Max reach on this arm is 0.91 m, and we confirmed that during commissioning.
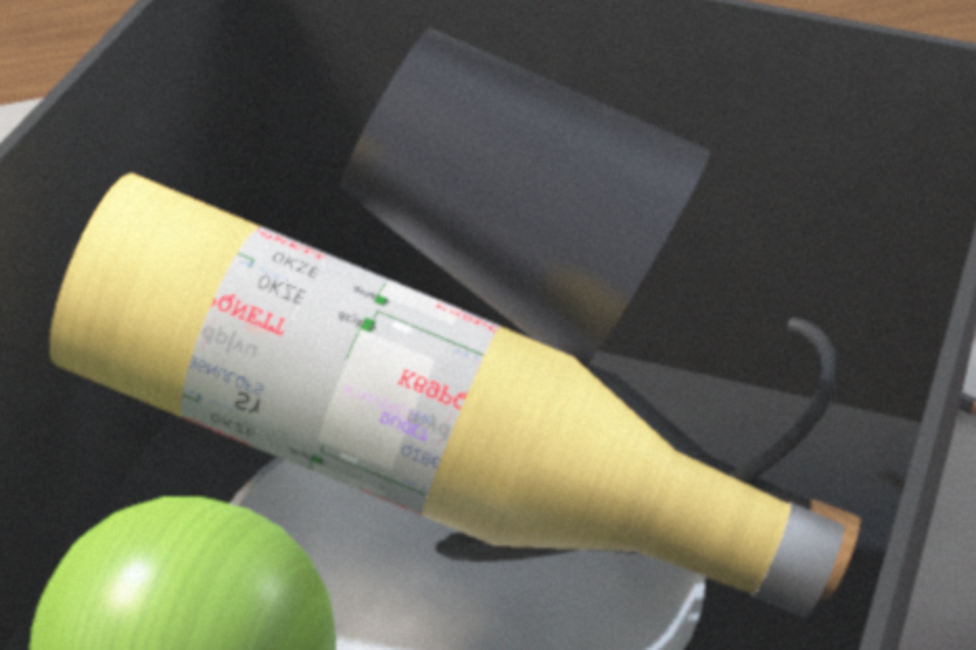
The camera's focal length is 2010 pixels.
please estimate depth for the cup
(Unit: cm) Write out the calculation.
True size ≈ 6.7 cm
Endpoints: (462, 281), (567, 88)
Apparent size = sqrt((567 - 462)^2 + (281 - 88)^2) = 220 px
Distance = focal length * true size / apparent size = 2010 * 6.7 / 220 = 61.2 cm
